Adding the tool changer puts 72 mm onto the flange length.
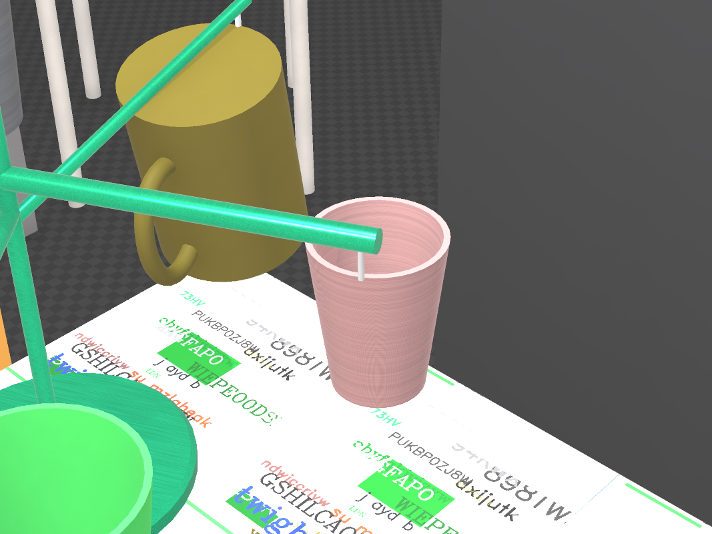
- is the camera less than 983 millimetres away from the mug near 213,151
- yes
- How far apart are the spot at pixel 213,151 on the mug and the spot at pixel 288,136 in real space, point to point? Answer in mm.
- A string stretched from the spot at pixel 213,151 on the mug to the spot at pixel 288,136 would measure 51 millimetres.
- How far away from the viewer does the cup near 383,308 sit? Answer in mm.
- The distance from the camera to the cup near 383,308 is 600 millimetres.
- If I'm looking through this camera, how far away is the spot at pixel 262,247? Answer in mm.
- The depth of the spot at pixel 262,247 is 735 millimetres.
